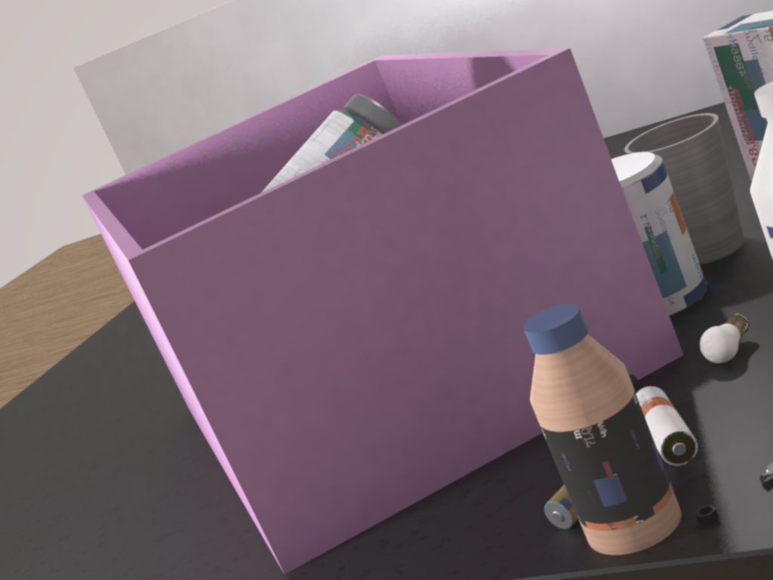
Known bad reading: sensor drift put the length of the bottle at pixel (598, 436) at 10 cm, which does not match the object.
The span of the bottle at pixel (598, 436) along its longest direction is 13.2 cm.
